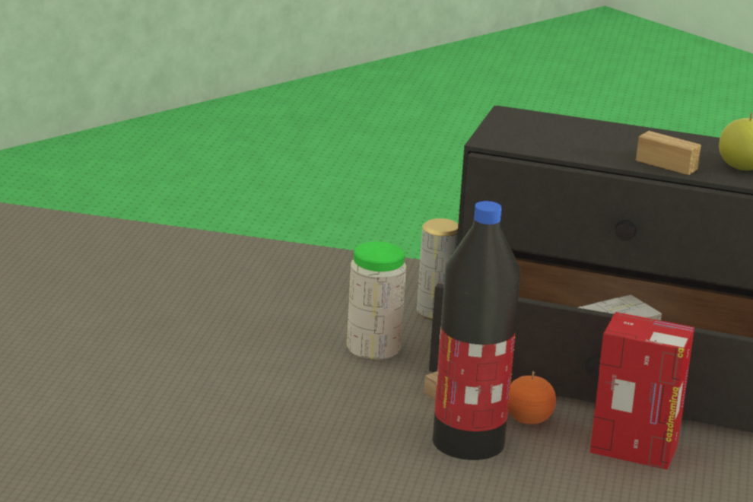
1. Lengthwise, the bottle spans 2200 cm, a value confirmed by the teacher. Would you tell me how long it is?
2200 cm can't be right. It looks like about 32 cm.
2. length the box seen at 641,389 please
17 cm
